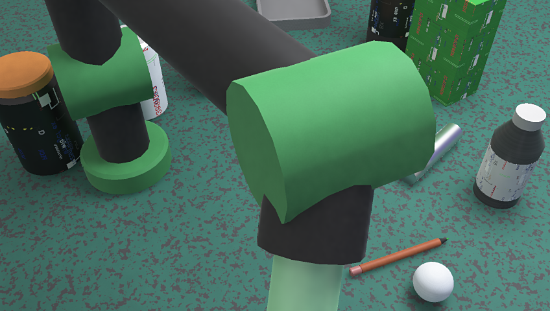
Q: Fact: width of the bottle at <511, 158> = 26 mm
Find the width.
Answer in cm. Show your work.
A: True size ≈ 2.6 cm (your figure)
No estimate is needed, so the answer is 2.6 cm.
